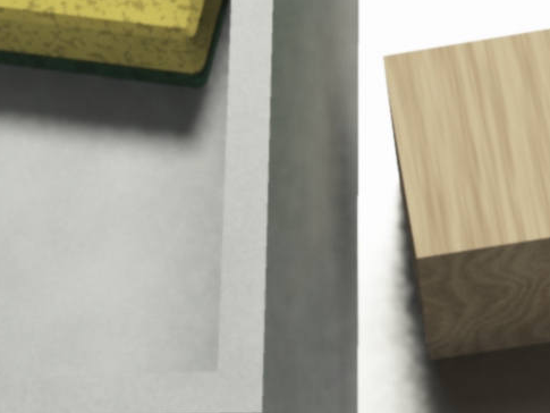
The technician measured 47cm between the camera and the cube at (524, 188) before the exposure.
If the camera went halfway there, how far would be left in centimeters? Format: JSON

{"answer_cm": 23.5}

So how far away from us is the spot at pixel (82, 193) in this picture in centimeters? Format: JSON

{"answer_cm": 53.6}

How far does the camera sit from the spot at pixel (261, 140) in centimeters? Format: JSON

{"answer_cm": 34.2}

